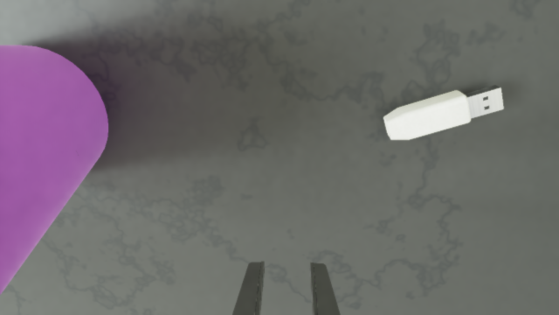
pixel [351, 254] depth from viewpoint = 17.9 centimetres.
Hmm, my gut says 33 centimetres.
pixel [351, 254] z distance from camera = 17.9 centimetres.
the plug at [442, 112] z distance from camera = 14 centimetres.
